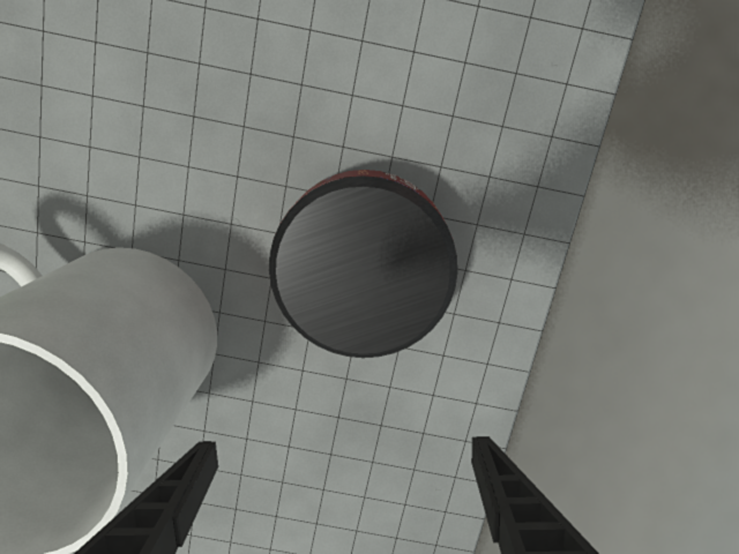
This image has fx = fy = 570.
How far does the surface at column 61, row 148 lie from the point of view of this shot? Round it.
~27cm
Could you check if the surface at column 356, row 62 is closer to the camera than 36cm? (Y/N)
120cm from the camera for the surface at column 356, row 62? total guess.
Y
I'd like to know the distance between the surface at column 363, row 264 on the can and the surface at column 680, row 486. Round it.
~23cm
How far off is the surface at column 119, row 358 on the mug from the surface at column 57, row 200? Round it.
~12cm
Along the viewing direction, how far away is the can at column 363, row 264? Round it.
~25cm
